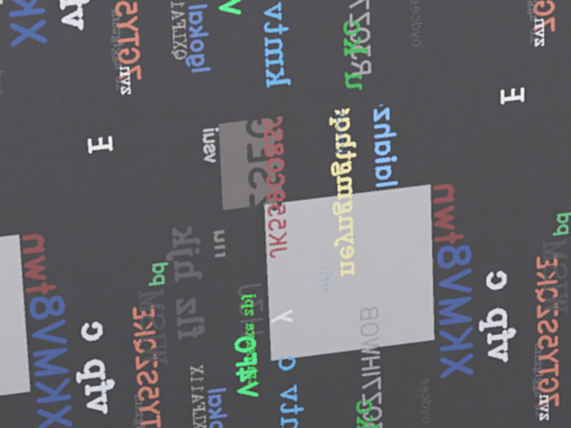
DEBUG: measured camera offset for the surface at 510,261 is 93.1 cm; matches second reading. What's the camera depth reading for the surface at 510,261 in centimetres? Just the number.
93.1
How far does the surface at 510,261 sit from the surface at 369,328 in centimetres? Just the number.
3.6
